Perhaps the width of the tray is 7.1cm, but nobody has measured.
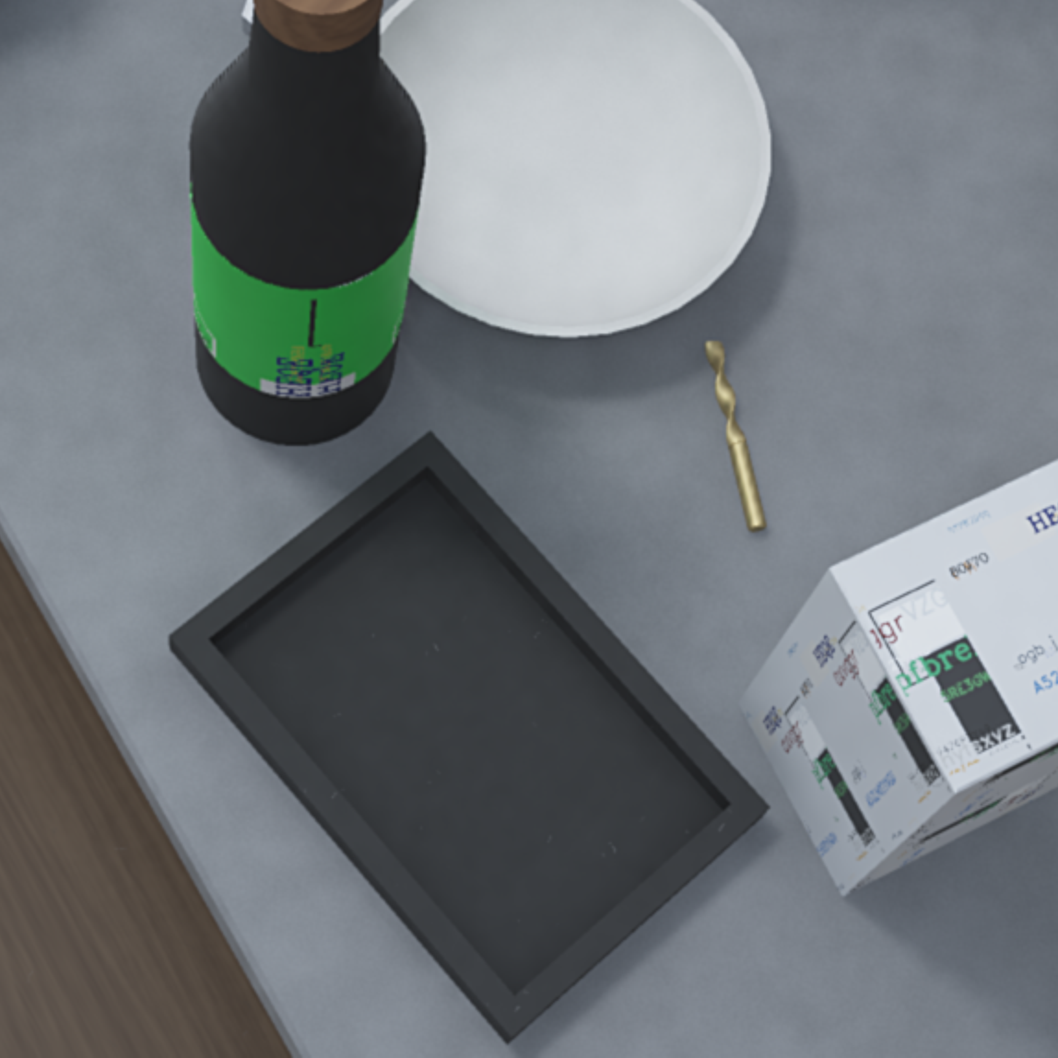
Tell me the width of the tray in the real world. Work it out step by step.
Depth ≈ 75.3 cm
Edges: (336, 841), (594, 612)
Apparent size = √((594 - 336)² + (841 - 612)²) = 345 px
Focal length ≈ 2670 px
Real size = depth × apparent size / focal length = 75.3 × 345 / 2670 = 9.7 cm
